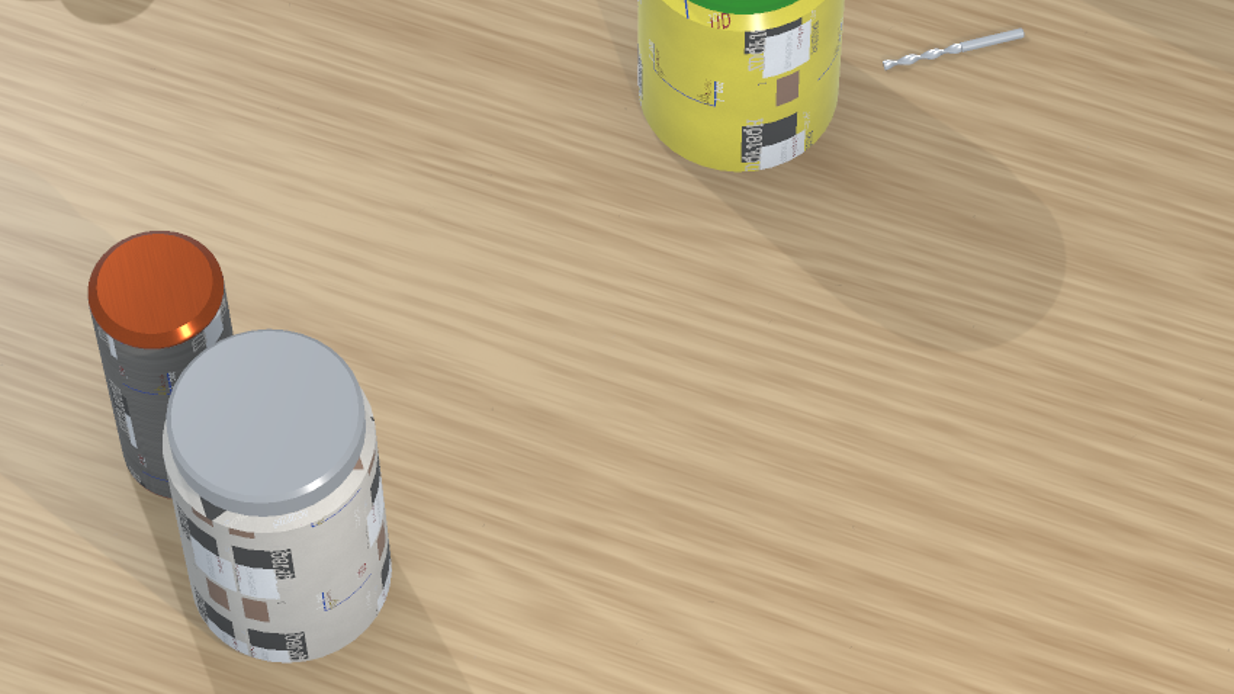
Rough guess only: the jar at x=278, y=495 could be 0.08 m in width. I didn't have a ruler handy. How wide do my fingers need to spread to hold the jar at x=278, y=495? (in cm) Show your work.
Depth ≈ 161.7 cm
Edge pixels: (177, 516), (380, 475)
Size in pixels = √((380 − 177)² + (516 − 475)²) = 207 px
Focal length ≈ 4220 px
True size = depth × size in pixels ÷ focal length = 161.7 × 207 ÷ 4220 = 7.9 cm
